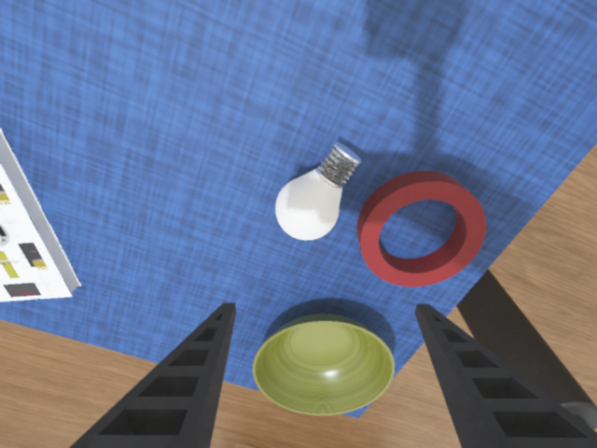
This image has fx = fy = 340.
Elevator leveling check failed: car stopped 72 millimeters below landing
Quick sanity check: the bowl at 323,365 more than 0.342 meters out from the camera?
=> Yes.
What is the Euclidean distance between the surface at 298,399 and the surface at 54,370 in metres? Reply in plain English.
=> The surface at 298,399 and the surface at 54,370 are 1.526 meters apart.
